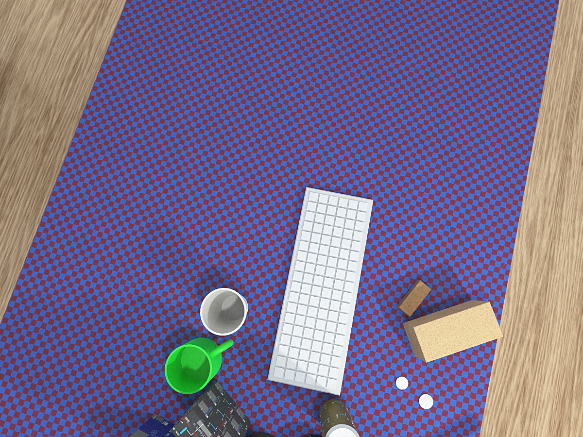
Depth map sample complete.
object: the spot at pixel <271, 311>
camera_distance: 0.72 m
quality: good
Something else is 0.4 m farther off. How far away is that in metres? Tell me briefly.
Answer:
That comes to 1.12 m.
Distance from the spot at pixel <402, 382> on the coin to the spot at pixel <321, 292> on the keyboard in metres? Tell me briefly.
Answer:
Straight line: 0.215 m.
